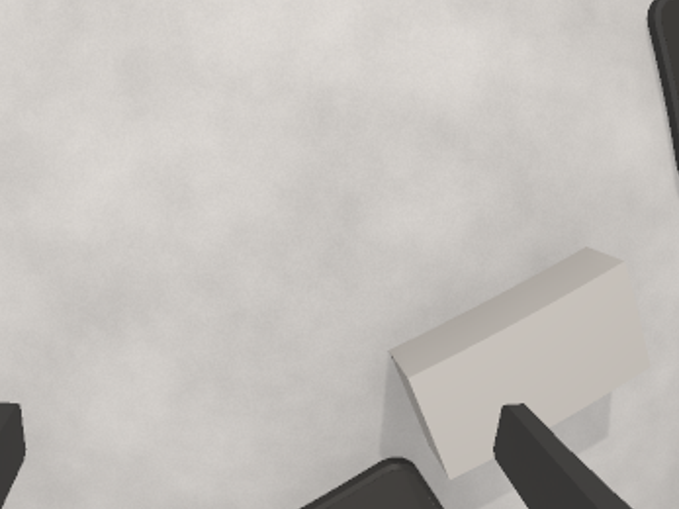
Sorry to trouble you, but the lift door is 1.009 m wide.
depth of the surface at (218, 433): 0.223 m
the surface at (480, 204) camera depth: 0.222 m
